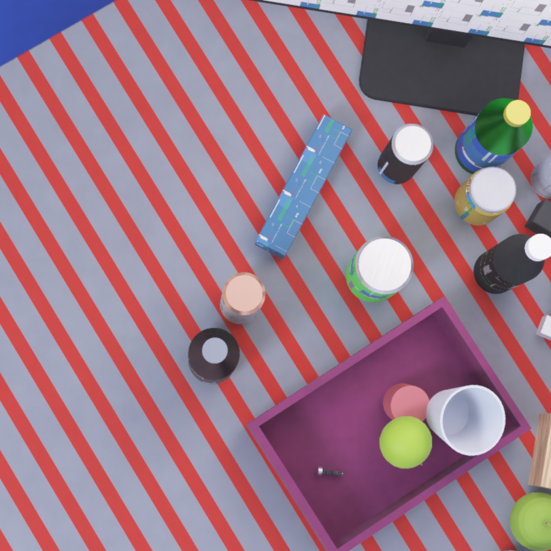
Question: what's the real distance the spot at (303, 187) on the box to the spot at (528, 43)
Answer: About 0.35 m

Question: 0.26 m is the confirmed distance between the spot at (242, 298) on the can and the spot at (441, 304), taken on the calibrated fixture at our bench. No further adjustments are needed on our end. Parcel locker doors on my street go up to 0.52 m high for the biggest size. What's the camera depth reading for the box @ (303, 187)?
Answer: About 1.7 m

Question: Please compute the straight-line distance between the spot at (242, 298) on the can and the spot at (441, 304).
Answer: 0.26 m

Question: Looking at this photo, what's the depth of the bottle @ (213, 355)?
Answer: About 1.52 m

